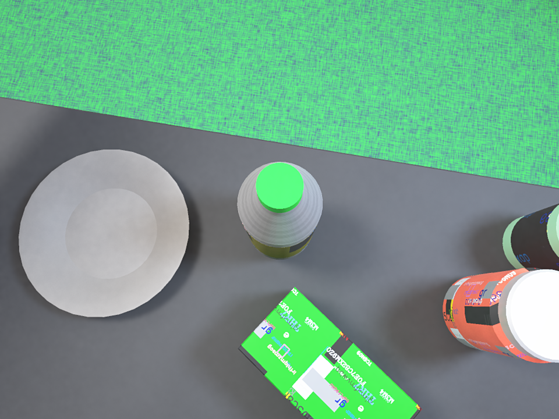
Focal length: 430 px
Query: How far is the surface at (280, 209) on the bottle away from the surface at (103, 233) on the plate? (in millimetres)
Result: About 226 mm.
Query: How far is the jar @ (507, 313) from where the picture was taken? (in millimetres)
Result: About 288 mm.
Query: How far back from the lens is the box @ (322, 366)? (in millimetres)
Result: About 321 mm.
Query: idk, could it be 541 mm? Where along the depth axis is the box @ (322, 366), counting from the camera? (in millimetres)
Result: About 321 mm.
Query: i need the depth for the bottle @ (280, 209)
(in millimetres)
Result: About 267 mm.
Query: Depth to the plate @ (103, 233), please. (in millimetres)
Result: About 414 mm.
